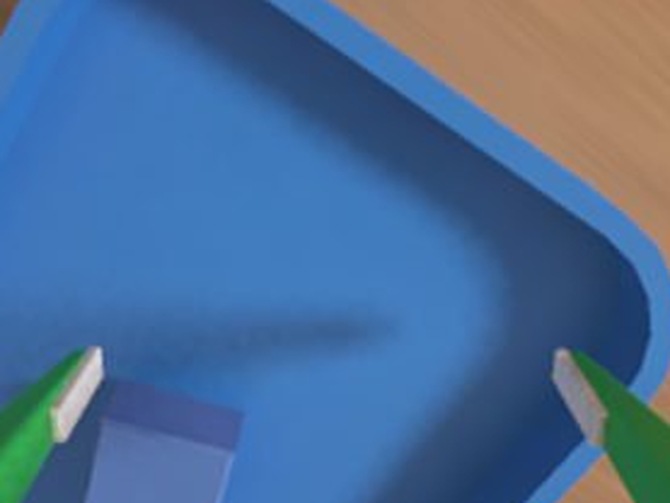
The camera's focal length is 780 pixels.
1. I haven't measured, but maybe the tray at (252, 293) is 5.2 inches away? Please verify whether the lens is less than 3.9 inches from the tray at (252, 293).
no
